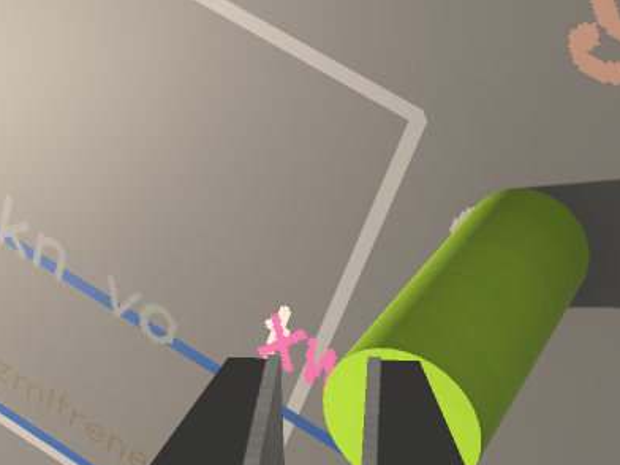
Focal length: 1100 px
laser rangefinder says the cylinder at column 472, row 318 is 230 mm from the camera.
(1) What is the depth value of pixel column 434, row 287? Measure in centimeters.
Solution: 24 centimetres
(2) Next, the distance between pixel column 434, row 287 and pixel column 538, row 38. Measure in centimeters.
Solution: 7.2 centimetres
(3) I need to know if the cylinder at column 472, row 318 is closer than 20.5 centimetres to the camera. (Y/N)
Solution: N
